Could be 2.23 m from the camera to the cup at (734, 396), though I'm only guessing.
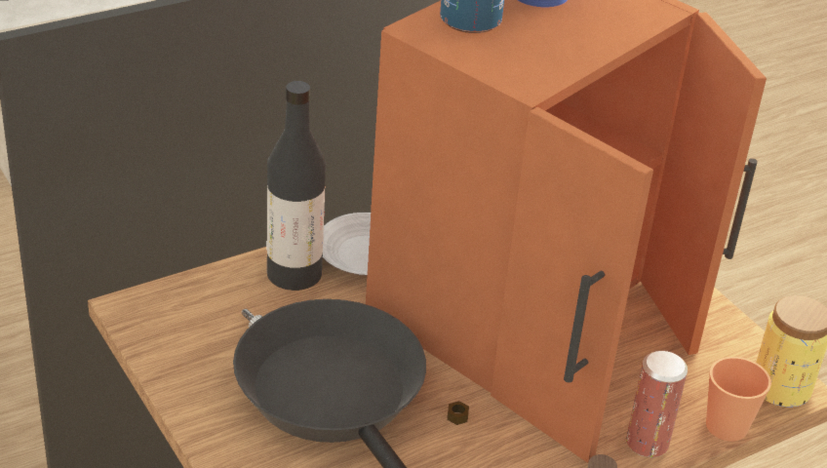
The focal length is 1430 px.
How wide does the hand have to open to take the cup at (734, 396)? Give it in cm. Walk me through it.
Depth ≈ 173.9 cm
Edge pixels: (709, 386), (758, 410)
Size in pixels = √((758 - 709)² + (410 - 386)²) = 55 px
Actual size = depth · size in pixels / focal length = 173.9 · 55 / 1430 = 6.7 cm
